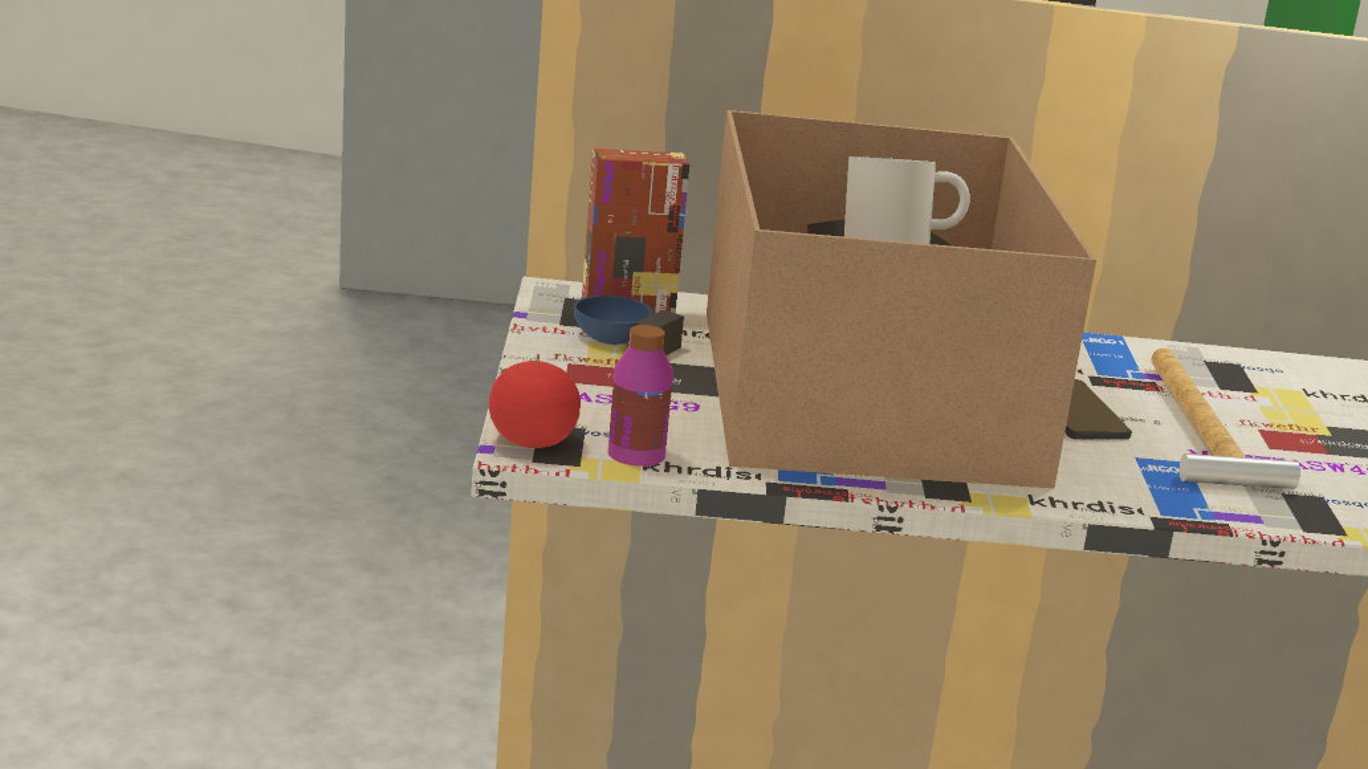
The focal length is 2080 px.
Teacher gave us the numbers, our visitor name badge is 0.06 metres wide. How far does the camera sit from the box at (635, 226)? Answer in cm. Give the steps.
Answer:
True size ~ 9.6 cm
Edges: (588, 227), (682, 234)
Size in the image = sqrt((682 - 588)**2 + (234 - 227)**2) = 94 px
Distance from the camera = focal length * true size / size in the image = 2080 * 9.6 / 94 = 212.4 cm
